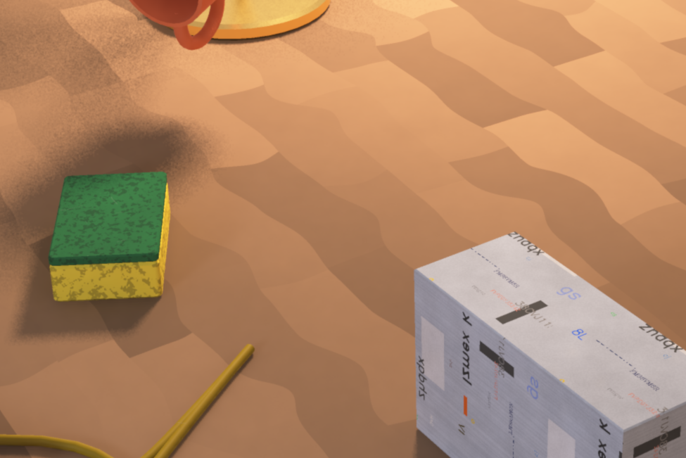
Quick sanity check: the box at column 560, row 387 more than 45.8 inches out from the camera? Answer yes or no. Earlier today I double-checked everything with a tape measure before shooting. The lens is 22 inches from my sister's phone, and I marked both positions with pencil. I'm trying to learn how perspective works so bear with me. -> No.
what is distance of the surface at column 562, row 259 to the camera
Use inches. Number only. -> 44
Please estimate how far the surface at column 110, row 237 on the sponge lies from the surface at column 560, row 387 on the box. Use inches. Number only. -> 14.1
